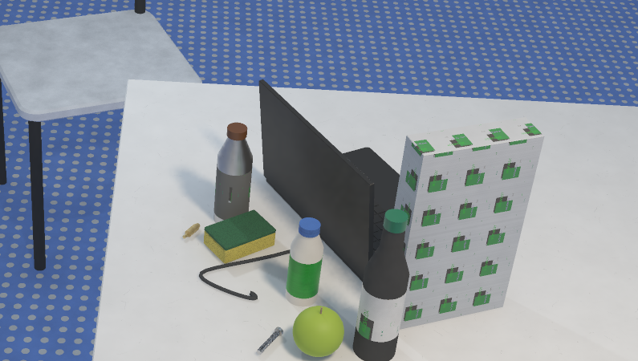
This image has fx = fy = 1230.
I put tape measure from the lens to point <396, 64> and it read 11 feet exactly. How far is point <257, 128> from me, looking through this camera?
5.8 feet
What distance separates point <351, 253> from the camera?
5 feet
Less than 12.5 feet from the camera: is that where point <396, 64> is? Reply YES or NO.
YES
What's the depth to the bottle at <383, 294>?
4.4 feet
